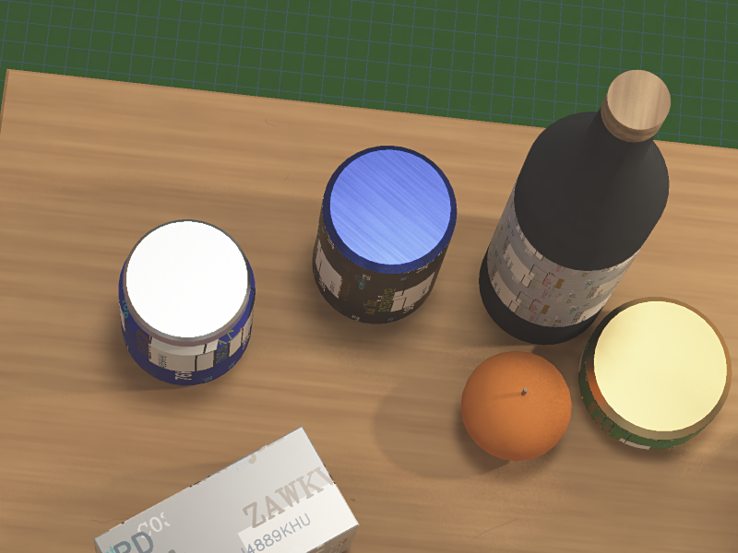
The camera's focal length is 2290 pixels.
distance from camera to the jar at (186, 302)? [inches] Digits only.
48.8
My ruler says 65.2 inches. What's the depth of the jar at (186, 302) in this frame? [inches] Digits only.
65.2
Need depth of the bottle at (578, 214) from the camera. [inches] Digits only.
60.6
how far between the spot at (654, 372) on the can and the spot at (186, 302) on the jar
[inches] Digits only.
14.5
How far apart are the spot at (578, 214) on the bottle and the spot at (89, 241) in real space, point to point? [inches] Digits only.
17.4
